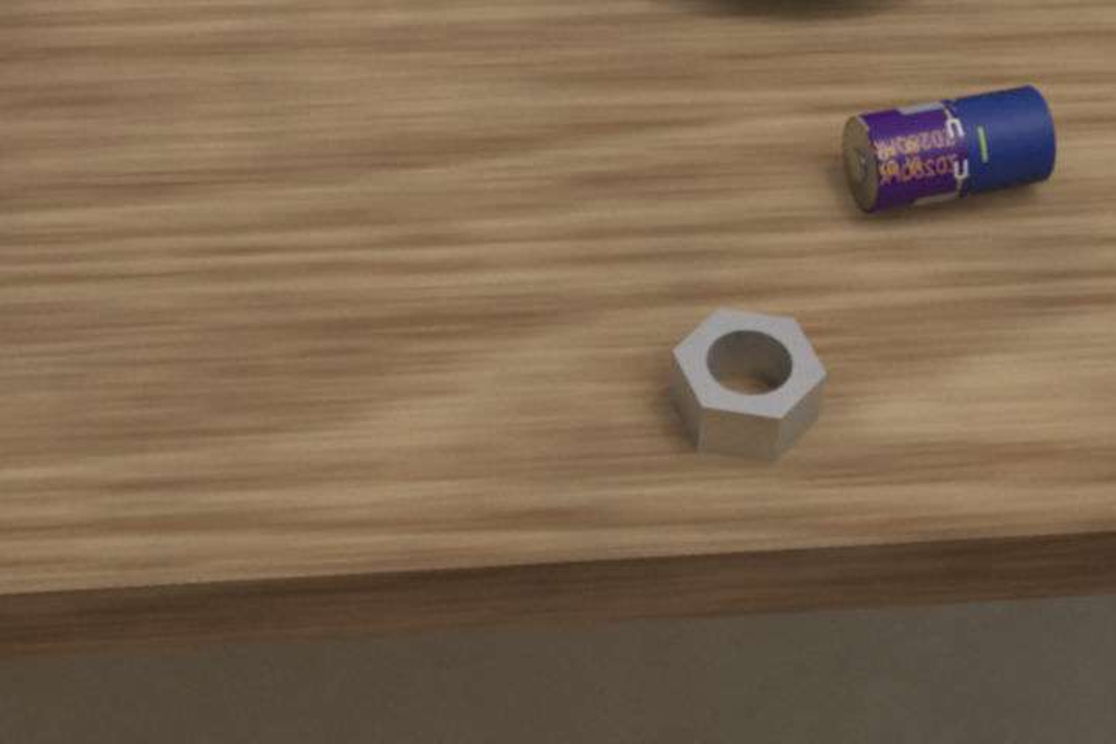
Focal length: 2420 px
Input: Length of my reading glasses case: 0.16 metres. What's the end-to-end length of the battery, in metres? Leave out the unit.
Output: 0.055
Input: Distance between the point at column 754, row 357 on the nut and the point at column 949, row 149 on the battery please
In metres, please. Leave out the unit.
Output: 0.081
